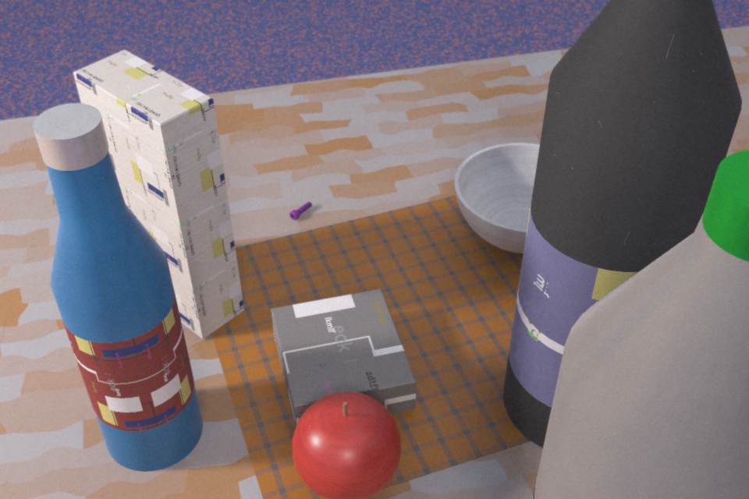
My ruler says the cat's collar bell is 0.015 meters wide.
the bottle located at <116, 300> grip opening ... 0.058 meters.
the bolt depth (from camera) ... 0.7 meters.
